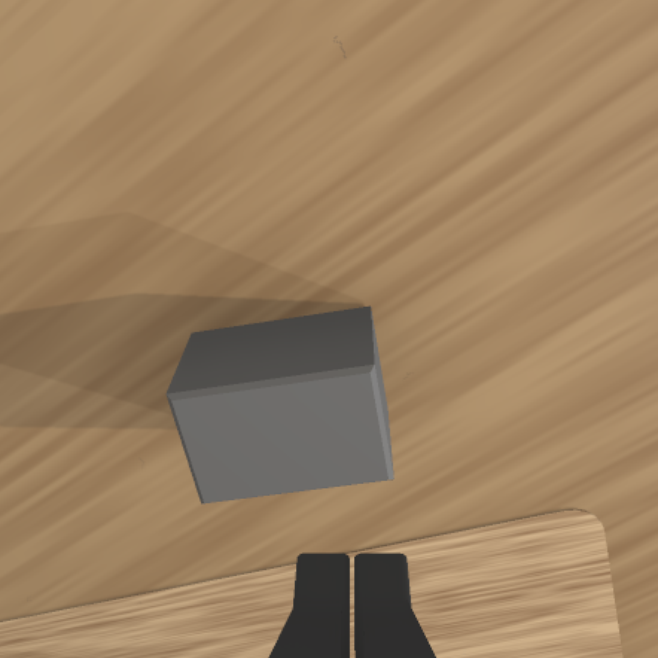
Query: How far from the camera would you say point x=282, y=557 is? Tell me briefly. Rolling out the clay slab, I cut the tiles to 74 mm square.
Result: I'd say 249 mm.
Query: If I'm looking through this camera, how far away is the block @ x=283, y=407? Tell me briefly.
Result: 180 mm from the camera.
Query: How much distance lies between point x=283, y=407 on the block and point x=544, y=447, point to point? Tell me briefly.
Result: I get 92 mm.
